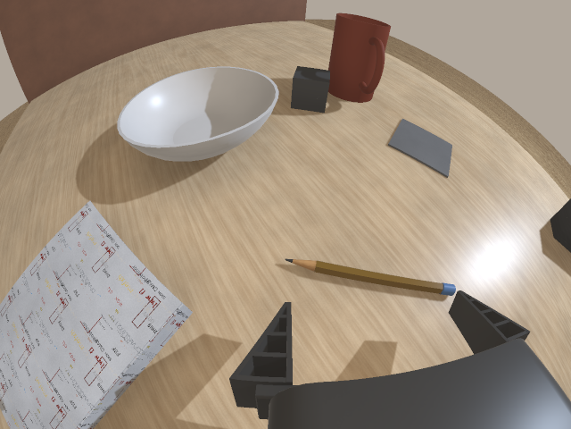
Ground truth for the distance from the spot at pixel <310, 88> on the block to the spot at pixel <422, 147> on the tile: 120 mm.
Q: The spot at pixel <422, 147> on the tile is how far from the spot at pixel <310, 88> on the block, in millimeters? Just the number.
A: 120
